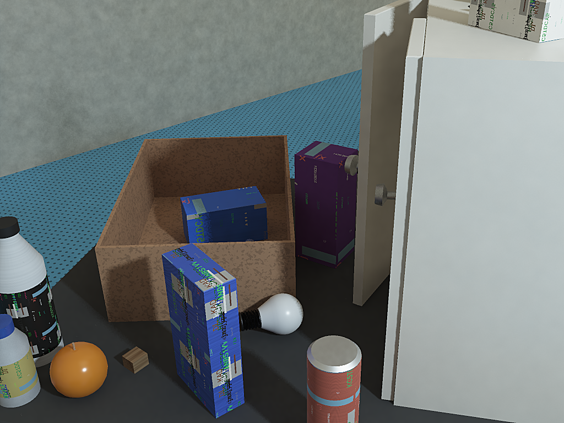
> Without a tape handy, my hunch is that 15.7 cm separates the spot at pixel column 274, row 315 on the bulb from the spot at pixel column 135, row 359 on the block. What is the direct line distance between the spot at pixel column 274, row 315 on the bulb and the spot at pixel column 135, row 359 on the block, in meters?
0.181 metres.
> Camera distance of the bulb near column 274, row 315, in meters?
0.813 metres.
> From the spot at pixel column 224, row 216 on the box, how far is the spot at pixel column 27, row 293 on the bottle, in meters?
0.349 metres.
